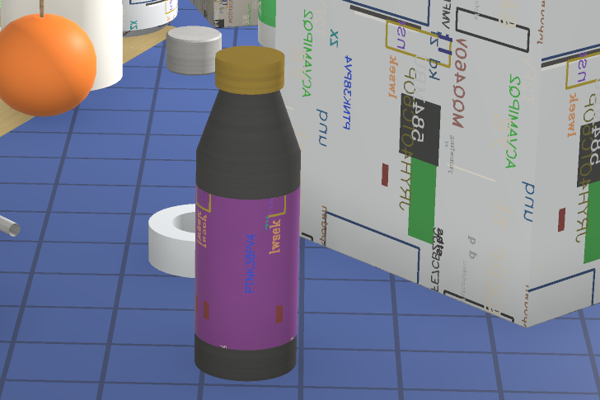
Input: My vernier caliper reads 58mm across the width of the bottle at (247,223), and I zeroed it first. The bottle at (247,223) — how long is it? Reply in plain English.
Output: 189mm end to end.
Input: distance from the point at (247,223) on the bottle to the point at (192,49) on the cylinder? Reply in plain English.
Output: It comes to 597mm.
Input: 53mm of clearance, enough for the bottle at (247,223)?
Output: Nope.
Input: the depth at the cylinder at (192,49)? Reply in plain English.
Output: The camera is 2061mm from the cylinder at (192,49).
